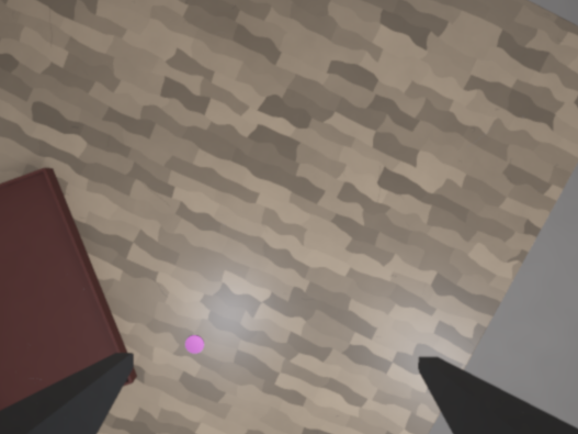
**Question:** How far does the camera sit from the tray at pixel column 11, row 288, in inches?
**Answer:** The tray at pixel column 11, row 288 sits about 15.8 in away.

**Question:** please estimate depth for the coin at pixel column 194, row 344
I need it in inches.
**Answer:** I'd estimate 16.5 in.

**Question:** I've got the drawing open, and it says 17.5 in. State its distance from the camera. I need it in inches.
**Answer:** Depth: 17.5 in.

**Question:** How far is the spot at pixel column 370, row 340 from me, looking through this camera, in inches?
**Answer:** 18.1 in from the camera.

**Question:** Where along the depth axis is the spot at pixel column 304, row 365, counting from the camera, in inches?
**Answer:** The camera is 18 in from the spot at pixel column 304, row 365.

